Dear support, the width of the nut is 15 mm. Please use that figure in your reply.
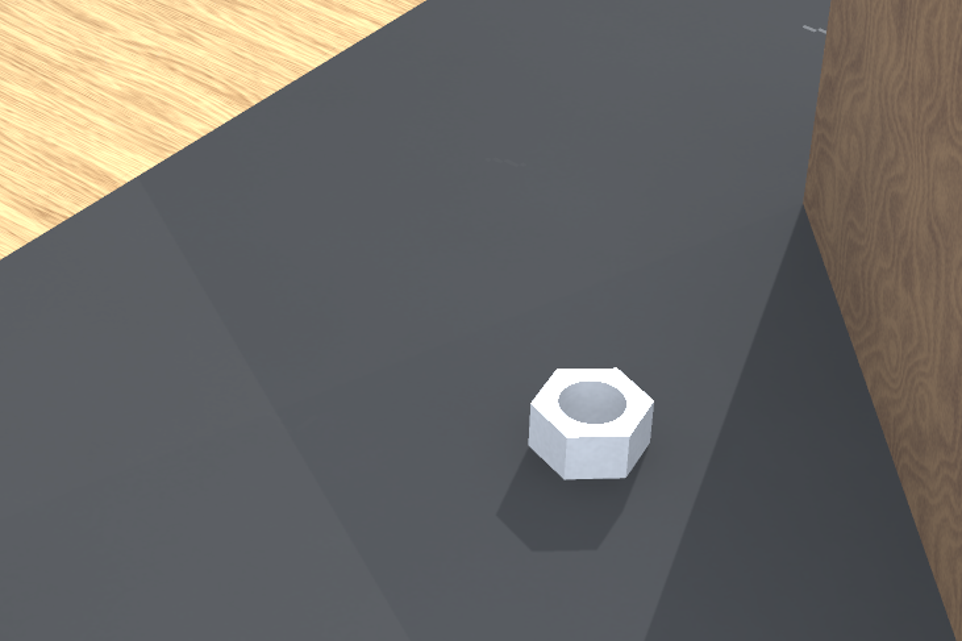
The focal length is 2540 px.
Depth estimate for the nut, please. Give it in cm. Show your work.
Physical size = 1.5 cm (given)
Edges: (529, 423), (650, 423)
Apparent size = 650 - 529 = 121 px
Distance = focal length · physical size / apparent size = 2540 · 1.5 / 121 = 31.5 cm
